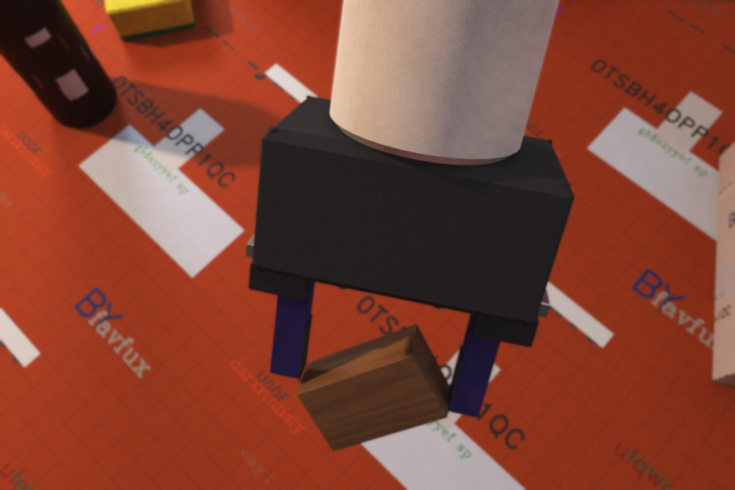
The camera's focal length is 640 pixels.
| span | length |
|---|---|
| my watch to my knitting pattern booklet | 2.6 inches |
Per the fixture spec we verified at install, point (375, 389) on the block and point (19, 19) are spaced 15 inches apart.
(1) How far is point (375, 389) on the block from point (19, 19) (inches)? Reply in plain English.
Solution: I get 15 inches.
